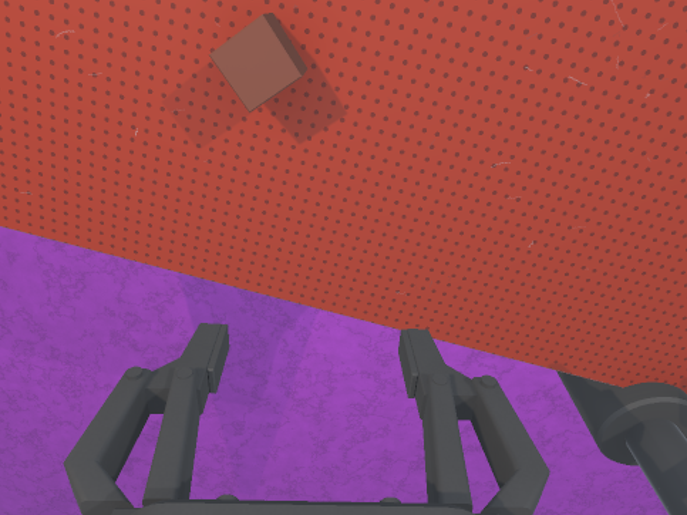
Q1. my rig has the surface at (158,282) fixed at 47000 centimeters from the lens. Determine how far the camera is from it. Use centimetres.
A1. That 47000 centimeters doesn't fit this picture. I'd estimate 150.5 centimeters.

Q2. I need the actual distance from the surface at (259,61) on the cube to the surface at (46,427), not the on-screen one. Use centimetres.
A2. 217.5 centimeters.

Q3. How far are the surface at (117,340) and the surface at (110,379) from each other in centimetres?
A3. 20.4 centimeters.

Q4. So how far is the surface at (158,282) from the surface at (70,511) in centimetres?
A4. 147.9 centimeters.

